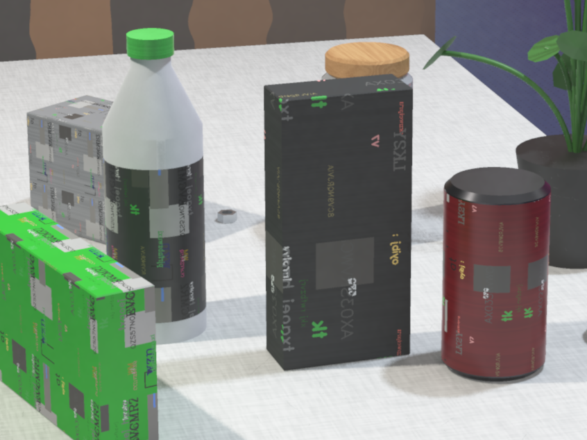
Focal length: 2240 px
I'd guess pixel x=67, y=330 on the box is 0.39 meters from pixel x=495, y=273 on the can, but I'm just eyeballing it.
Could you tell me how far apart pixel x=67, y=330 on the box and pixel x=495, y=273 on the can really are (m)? 0.27 meters
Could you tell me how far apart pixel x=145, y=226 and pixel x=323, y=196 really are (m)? 0.12 meters
